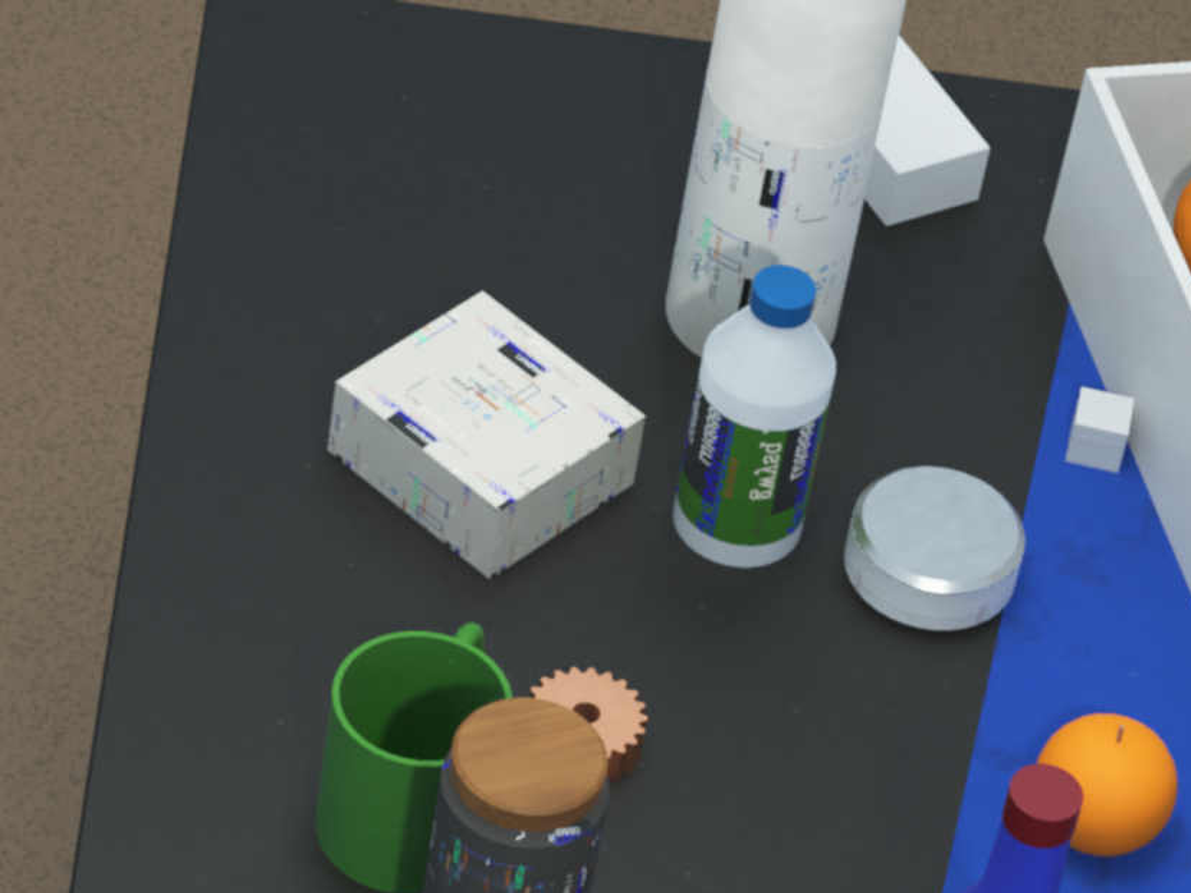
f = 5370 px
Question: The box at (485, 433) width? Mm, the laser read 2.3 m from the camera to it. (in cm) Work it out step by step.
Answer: Distance from the camera = 230.0 cm (from the question)
Endpoints: (384, 352), (588, 514)
Size in the image = √((588 - 384)² + (514 - 352)²) = 260 px
Physical size = distance from the camera · size in the image / focal length = 230.0 · 260 / 5370 = 11.1 cm
